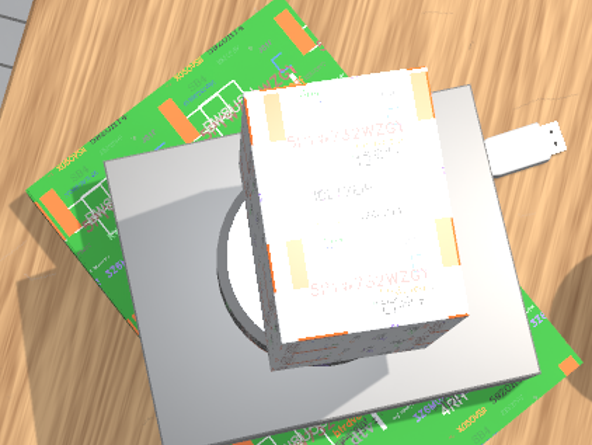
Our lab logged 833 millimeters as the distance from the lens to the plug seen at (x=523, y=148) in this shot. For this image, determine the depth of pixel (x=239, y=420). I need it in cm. about 75.3 centimetres
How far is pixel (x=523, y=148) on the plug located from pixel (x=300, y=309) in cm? about 26.7 centimetres
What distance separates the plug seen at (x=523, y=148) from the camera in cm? 83.3 centimetres
